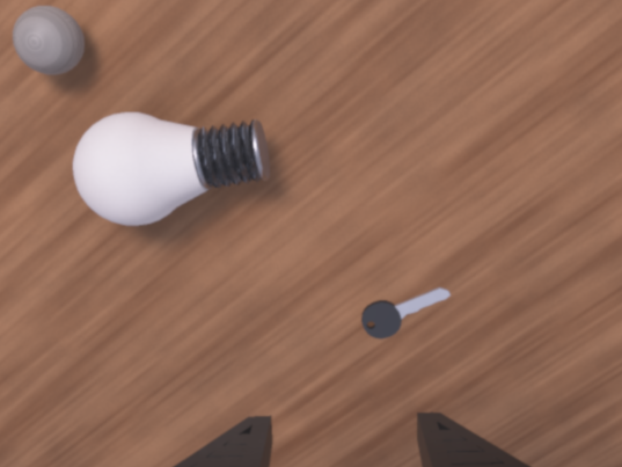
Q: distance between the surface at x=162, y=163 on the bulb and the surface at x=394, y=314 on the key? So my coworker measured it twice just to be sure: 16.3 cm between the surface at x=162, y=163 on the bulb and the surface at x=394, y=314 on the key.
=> 16.3 cm
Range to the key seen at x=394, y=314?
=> Around 39 cm
